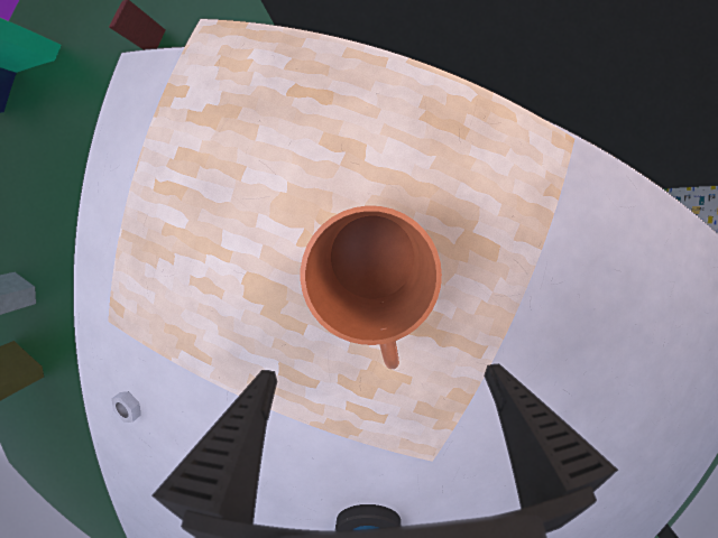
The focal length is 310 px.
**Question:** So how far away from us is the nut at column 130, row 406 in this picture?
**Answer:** The range from the camera to the nut at column 130, row 406 is 31.3 centimeters.

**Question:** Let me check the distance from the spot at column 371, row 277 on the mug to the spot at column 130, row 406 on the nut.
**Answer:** Measured in 3D, the distance from the spot at column 371, row 277 on the mug to the spot at column 130, row 406 on the nut is 36.1 centimeters.

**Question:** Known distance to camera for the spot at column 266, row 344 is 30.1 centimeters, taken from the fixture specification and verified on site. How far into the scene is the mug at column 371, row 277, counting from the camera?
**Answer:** The mug at column 371, row 277 sits 28.1 centimeters from the camera.

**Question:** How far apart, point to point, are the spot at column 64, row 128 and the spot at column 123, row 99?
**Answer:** The distance from the spot at column 64, row 128 to the spot at column 123, row 99 is 185 centimeters.

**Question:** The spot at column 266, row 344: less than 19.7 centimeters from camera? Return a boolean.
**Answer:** false

